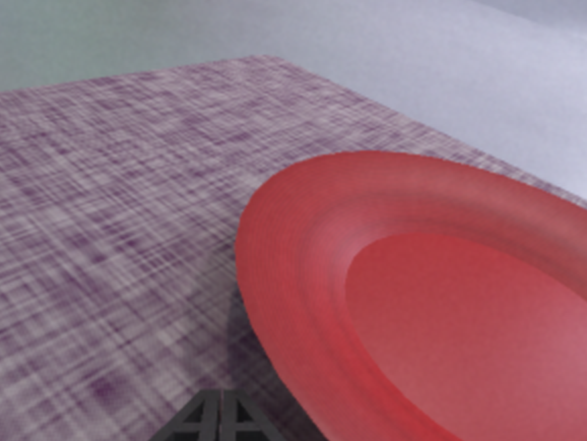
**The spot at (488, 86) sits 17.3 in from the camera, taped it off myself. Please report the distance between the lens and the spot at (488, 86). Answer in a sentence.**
The range from the camera to the spot at (488, 86) is 17.3 in.

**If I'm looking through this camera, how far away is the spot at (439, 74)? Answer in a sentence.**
Seen from the camera, the spot at (439, 74) lies at a depth of 17.2 in.

